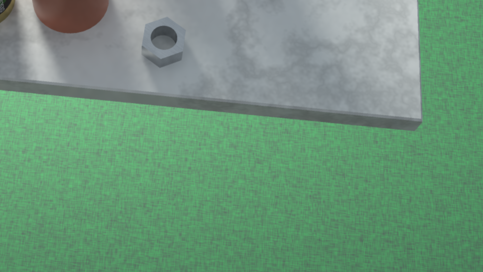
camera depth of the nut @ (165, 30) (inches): 34
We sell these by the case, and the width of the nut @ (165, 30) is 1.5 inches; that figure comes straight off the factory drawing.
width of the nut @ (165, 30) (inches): 1.5
